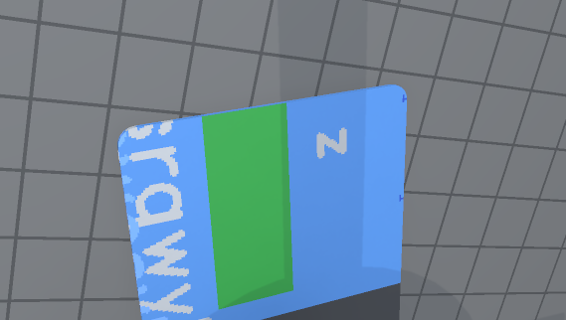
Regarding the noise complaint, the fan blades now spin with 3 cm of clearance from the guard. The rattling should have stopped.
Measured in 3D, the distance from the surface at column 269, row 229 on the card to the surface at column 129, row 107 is 4 cm.
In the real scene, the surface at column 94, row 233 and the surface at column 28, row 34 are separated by 4 cm, point to point.
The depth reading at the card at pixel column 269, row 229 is 13 cm.
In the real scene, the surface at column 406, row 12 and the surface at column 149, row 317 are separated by 7 cm, point to point.
